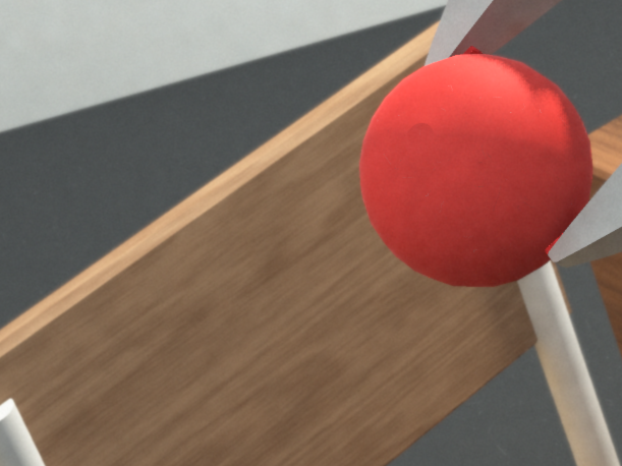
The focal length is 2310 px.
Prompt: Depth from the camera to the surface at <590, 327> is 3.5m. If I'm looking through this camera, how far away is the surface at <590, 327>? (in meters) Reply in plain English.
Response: The stated value is 3.5m.

